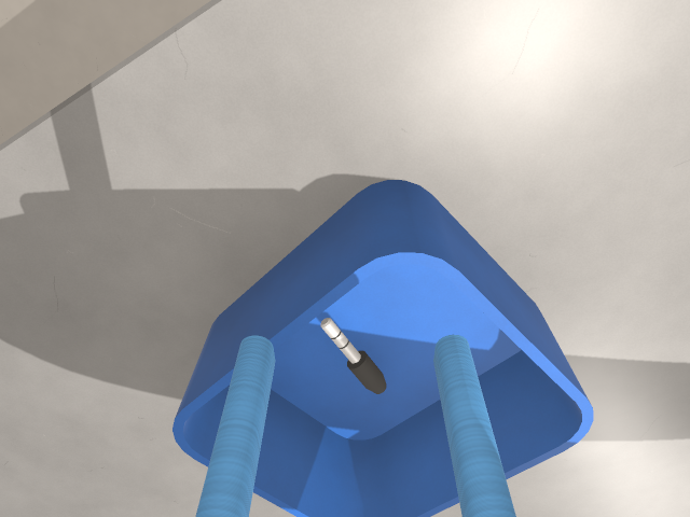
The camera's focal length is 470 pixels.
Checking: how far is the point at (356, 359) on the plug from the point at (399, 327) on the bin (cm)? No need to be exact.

3

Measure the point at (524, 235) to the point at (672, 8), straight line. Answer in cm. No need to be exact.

10

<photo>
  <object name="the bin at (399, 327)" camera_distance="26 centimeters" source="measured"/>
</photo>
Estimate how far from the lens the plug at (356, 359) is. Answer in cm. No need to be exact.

26

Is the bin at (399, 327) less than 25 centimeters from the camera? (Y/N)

N

